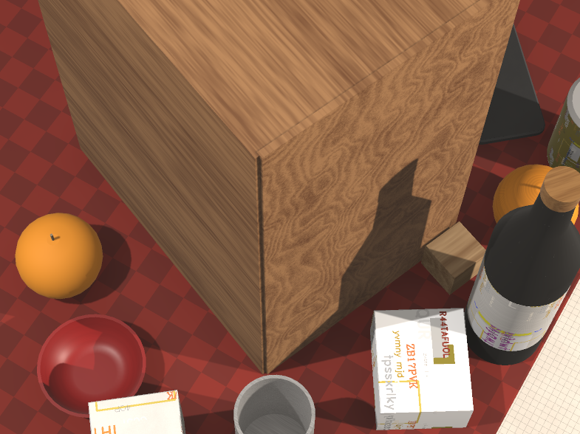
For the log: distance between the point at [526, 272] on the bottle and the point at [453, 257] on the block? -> 18.2 cm
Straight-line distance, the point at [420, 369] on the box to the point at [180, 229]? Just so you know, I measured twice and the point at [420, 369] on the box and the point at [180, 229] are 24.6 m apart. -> That 24.6 m doesn't fit this picture. I'd estimate 24.6 cm.
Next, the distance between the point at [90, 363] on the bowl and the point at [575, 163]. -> 49.8 cm
